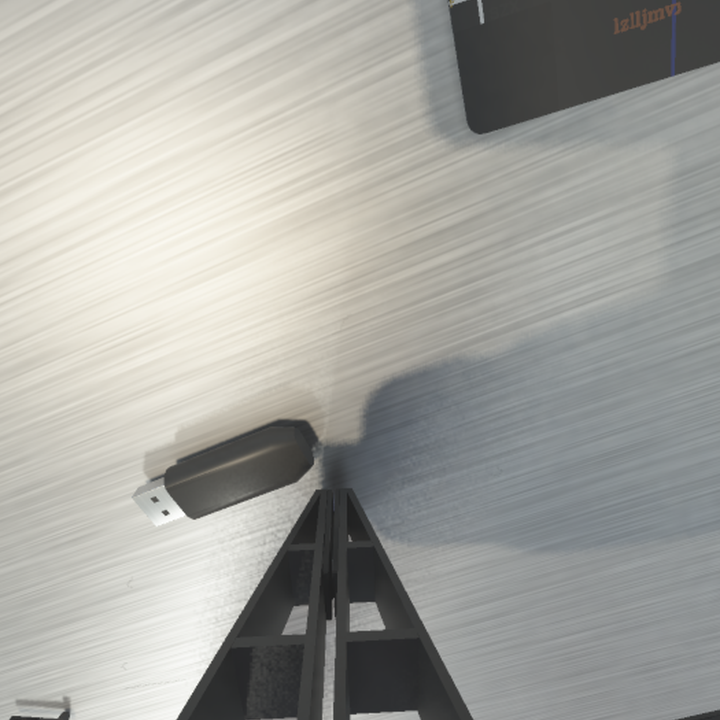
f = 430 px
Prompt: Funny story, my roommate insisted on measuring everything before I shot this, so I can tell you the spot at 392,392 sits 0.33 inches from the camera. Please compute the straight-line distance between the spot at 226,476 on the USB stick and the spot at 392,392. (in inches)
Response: approx. 2 inches

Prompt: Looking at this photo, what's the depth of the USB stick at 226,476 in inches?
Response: approx. 4.5 inches

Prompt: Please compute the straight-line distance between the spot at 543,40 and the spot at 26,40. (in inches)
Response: approx. 3.9 inches

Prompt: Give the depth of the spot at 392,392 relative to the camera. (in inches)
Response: It looks closer to 4.5 inches, so I'd double-check that 0.33 inches.

